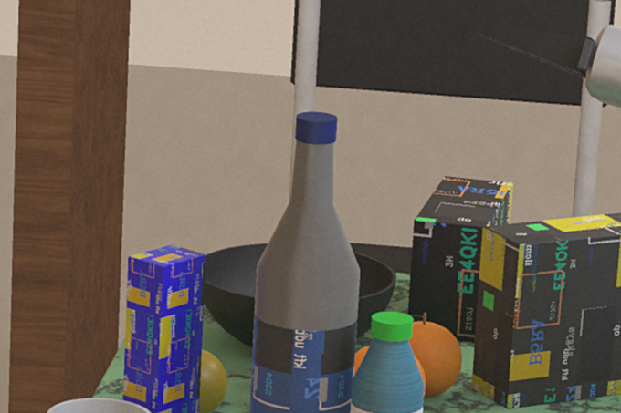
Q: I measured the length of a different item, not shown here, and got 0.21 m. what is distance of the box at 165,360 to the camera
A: 2.15 m
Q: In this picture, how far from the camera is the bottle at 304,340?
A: 2.1 m
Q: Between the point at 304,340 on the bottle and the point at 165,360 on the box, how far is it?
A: 0.11 m
